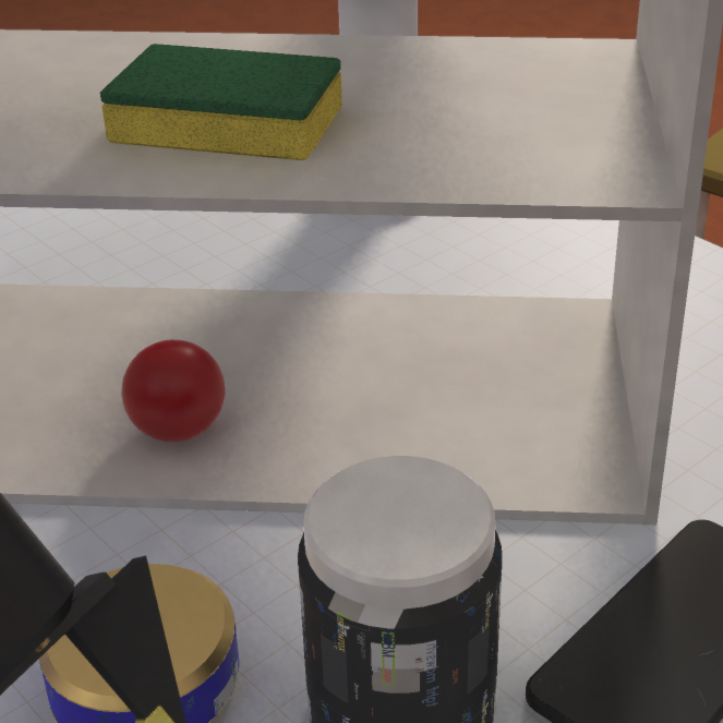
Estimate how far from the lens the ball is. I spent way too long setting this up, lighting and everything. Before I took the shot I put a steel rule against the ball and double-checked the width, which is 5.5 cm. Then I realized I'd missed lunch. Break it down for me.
True size ≈ 5.5 cm (your figure)
Edges: (121, 390), (224, 390)
Size in pixels = 224 - 121 = 103 px
Focal length ≈ 1260 px
Depth = focal length × true size / size in pixels = 1260 × 5.5 / 103 = 67.3 cm
